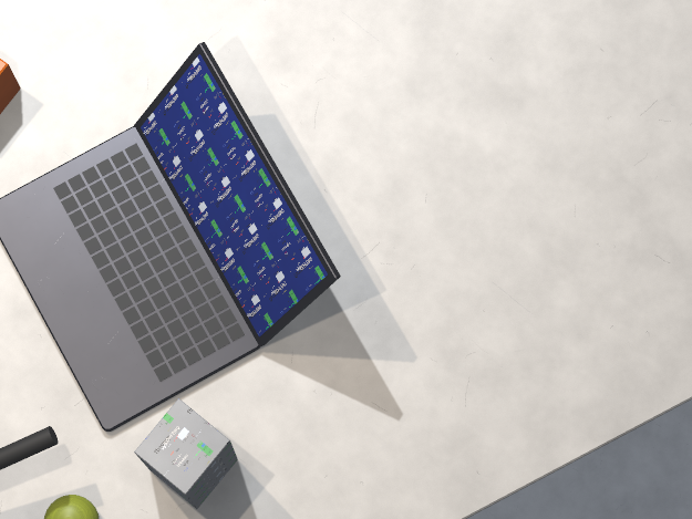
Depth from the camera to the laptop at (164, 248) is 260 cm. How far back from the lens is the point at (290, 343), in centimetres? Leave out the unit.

259

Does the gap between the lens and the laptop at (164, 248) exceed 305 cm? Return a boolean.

False

